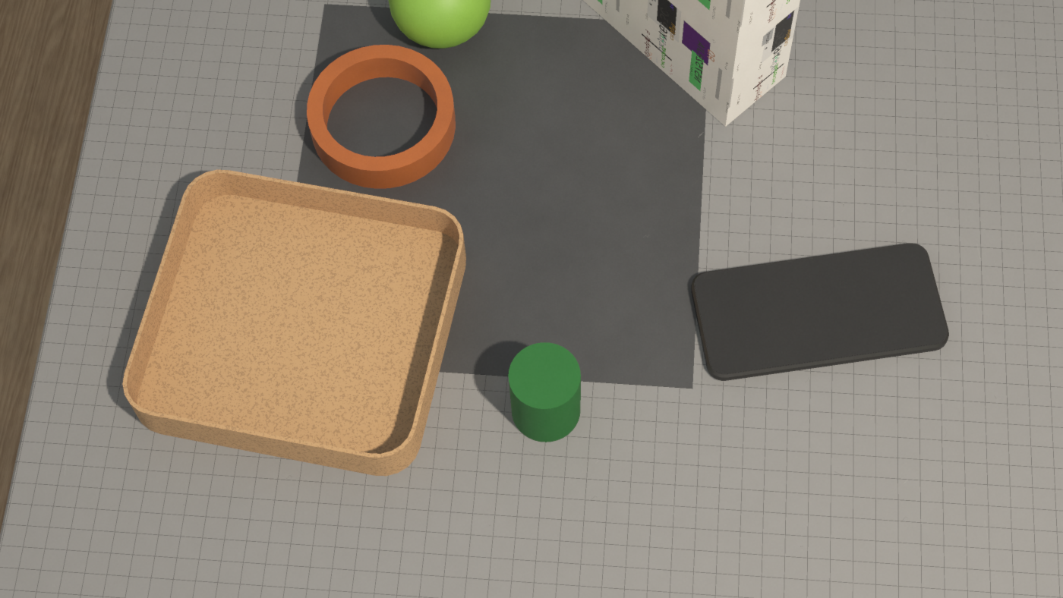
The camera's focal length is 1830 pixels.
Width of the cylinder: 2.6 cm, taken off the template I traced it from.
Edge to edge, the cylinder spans 2.6 cm.
